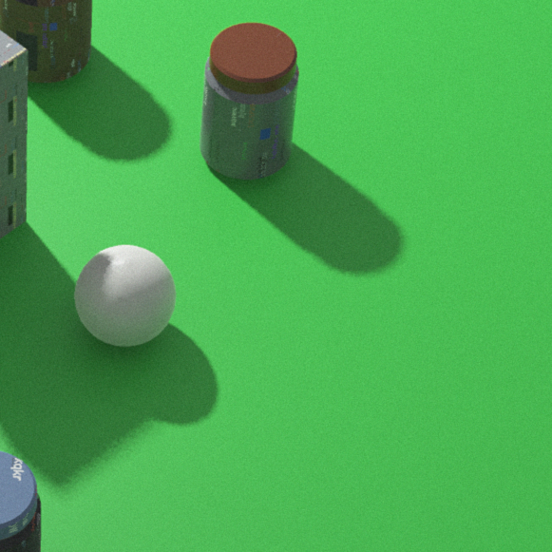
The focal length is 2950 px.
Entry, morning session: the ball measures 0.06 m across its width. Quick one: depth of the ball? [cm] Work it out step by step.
Real span = 6.0 cm (from the question)
Edges: (80, 273), (169, 317)
Span in pixels = √((169 − 80)² + (317 − 273)²) = 99 px
Distance = focal length × real span / span in pixels = 2950 × 6.0 / 99 = 178.8 cm
